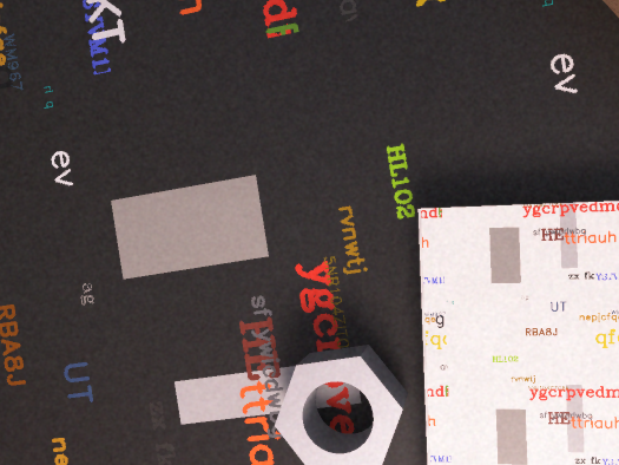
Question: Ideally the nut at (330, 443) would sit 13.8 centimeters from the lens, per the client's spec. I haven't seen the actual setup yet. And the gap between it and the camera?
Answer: 23.6 centimeters

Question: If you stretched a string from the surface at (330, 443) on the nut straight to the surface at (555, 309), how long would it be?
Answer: 9 centimeters

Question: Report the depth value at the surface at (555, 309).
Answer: 21.6 centimeters

